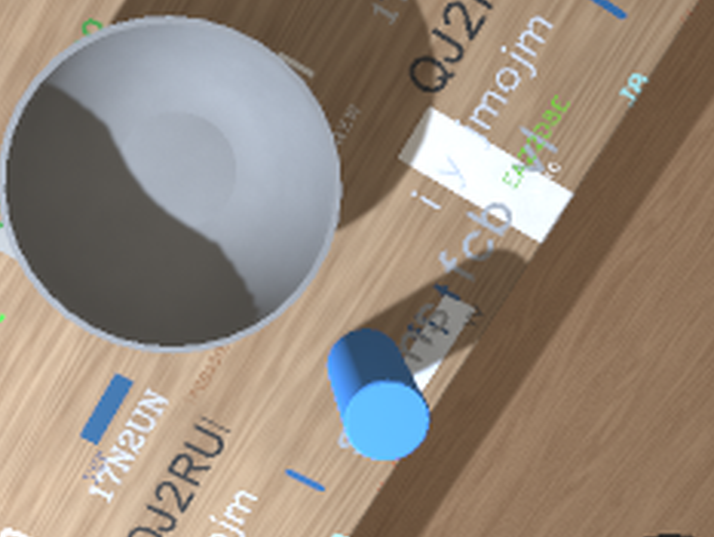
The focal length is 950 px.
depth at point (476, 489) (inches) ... 54
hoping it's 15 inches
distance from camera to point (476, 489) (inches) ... 54
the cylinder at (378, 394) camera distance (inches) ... 16
